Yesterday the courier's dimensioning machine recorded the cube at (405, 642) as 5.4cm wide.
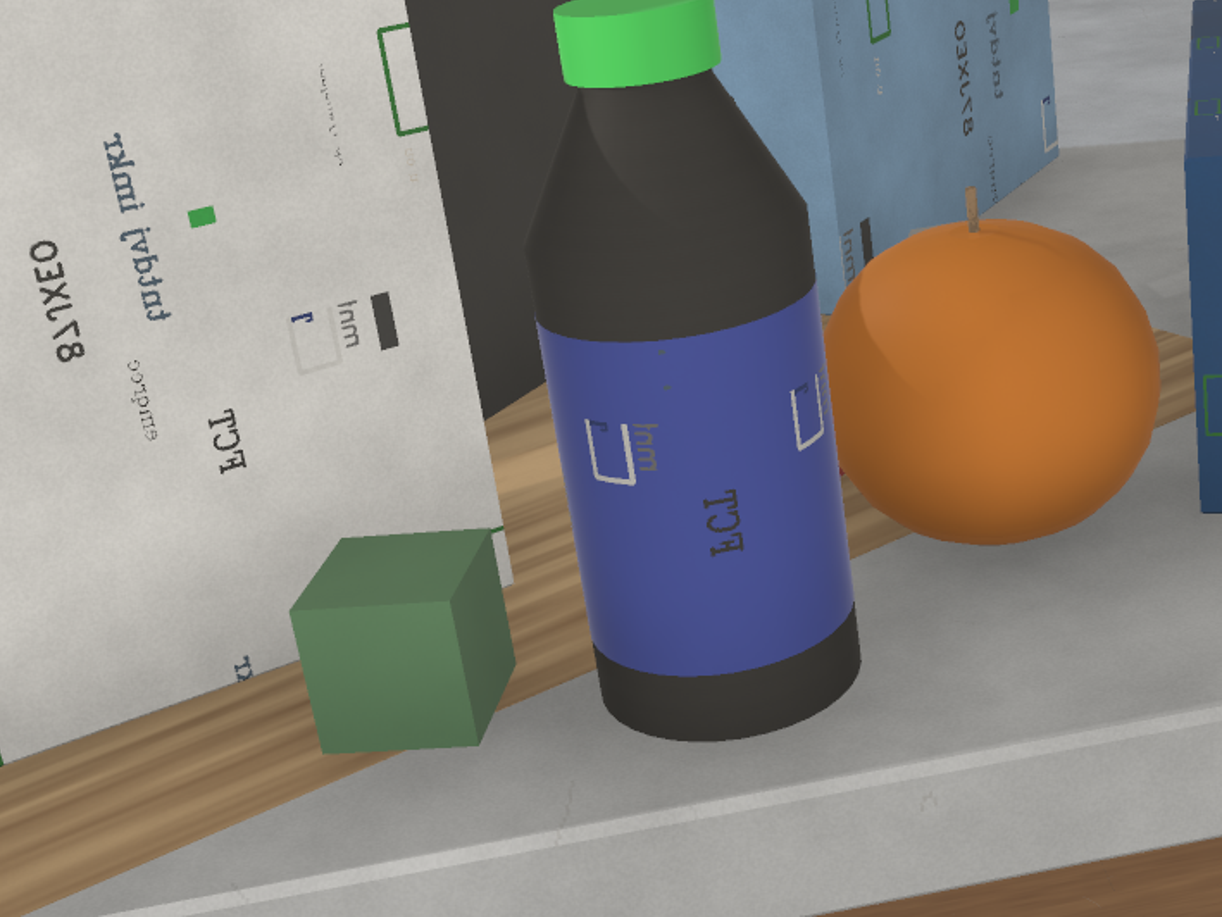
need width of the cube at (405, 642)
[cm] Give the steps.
Actual span ≈ 5.4 cm (from the question)
No estimate is needed, so the answer is 5.4 cm.
